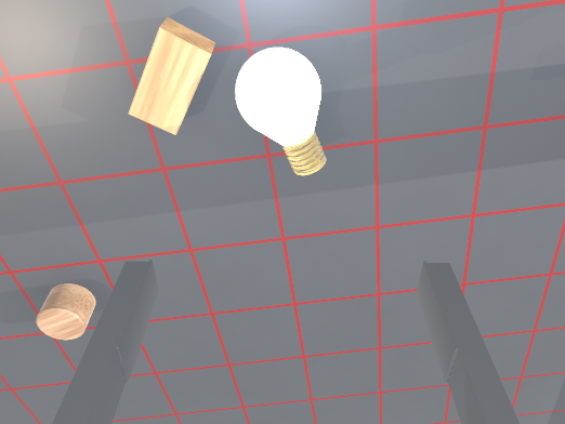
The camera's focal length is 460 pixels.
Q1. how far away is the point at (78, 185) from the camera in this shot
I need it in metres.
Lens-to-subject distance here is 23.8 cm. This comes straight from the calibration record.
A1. 0.238m.

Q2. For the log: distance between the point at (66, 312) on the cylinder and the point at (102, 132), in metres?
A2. ~0.108m.

